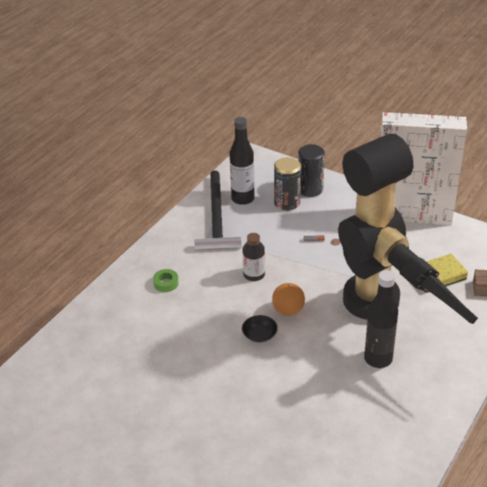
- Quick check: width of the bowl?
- Approximately 0.08 m.
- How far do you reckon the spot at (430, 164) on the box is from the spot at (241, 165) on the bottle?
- Approximately 0.45 m.
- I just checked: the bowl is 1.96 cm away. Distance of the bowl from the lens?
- About 1.96 m, going by the photo. Is 1.96 cm a typo?
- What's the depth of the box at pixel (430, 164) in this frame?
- Approximately 2.12 m.
